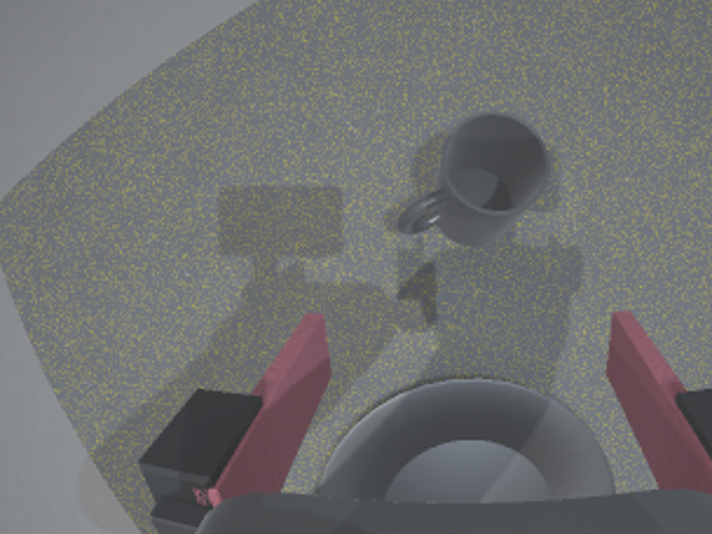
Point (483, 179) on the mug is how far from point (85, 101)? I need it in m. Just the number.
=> 1.508
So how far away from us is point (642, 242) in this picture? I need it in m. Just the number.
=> 0.397
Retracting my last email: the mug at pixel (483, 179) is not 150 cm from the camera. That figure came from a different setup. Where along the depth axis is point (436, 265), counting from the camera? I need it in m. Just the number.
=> 0.413
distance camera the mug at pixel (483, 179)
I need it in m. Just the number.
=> 0.414
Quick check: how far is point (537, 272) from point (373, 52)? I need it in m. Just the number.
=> 0.254
